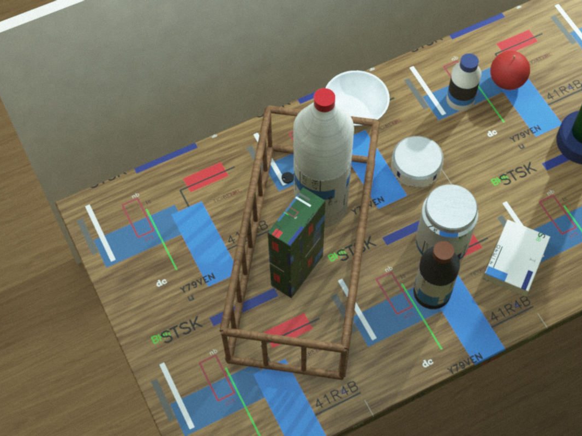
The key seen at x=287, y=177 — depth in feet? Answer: 5.6
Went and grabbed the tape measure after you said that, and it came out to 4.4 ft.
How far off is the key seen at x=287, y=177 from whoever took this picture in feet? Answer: 4.4
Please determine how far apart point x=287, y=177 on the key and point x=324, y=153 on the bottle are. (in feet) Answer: 0.7
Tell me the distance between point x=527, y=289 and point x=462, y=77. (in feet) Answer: 1
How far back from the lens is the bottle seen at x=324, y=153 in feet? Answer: 3.8
